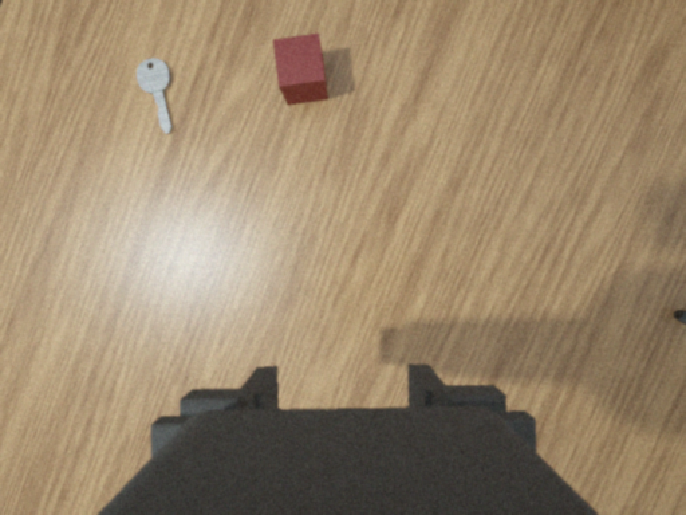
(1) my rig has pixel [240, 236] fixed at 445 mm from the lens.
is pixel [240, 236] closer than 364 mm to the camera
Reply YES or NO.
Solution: NO.
